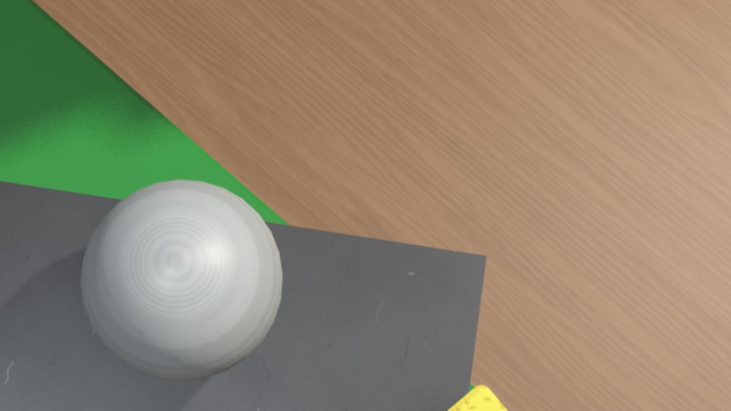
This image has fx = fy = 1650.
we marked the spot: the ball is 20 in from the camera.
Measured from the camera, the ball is 20 in away.
